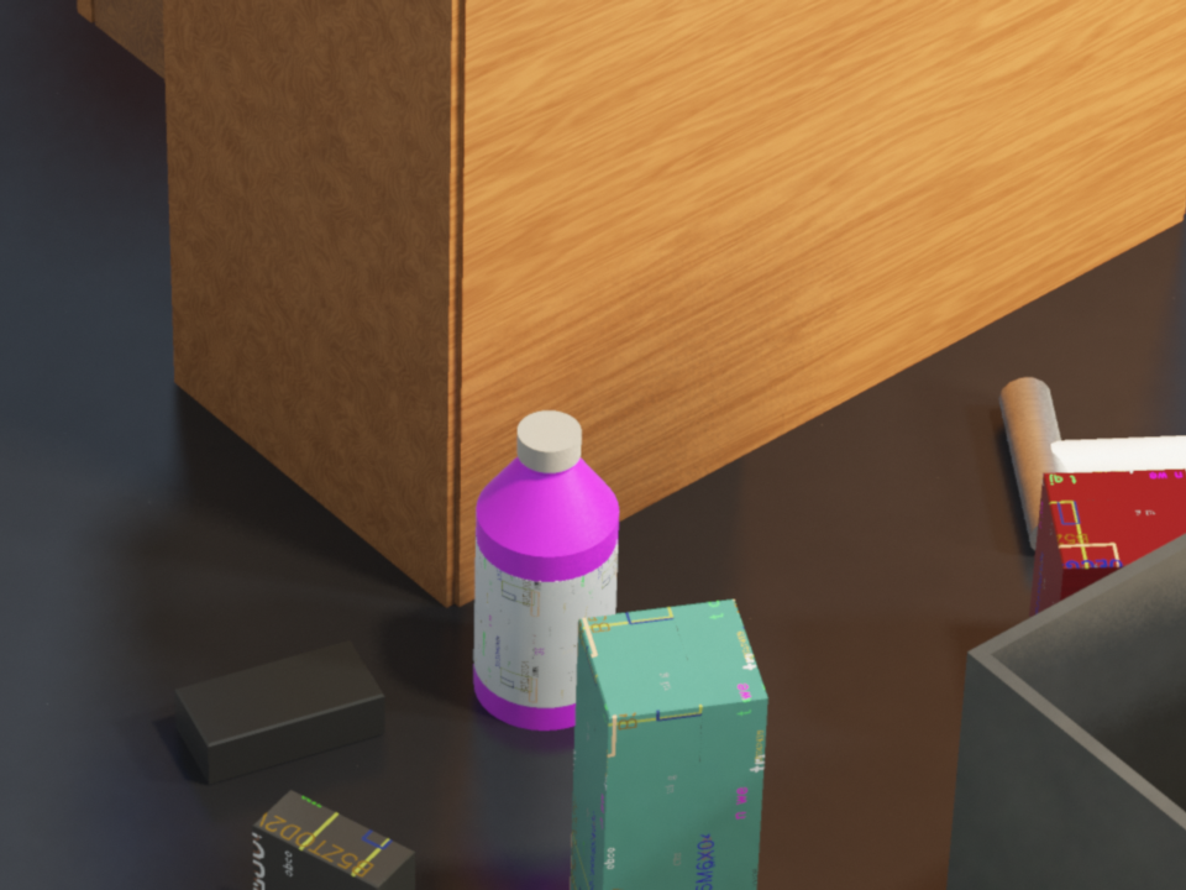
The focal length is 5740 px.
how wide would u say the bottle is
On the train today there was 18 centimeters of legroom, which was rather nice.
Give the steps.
Distance ≈ 272.8 cm
Edge pixels: (476, 569), (616, 571)
Size in pixels = √((616 − 476)² + (571 − 569)²) = 140 px
Physical size = distance × size in pixels / focal length = 272.8 × 140 / 5740 = 6.7 cm
